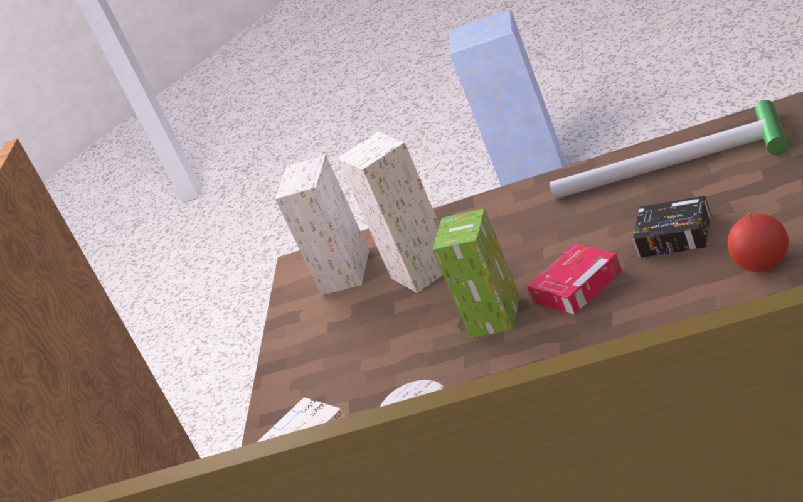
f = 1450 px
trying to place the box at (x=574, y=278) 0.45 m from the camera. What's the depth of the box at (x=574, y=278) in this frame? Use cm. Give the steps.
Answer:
True size ≈ 10.3 cm
Endpoints: (544, 306), (605, 251)
Size in pixels = √((605 - 544)² + (306 - 251)²) = 82 px
Depth = focal length × true size / size in pixels = 1450 × 10.3 / 82 = 182.1 cm
